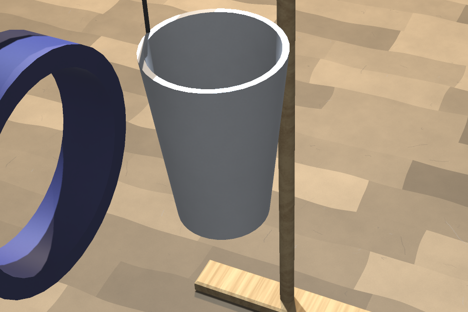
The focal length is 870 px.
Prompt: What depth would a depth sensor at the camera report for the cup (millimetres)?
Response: 366 mm

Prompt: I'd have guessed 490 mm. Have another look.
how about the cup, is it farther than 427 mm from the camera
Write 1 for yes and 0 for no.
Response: 0

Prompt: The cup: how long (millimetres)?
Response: 108 mm

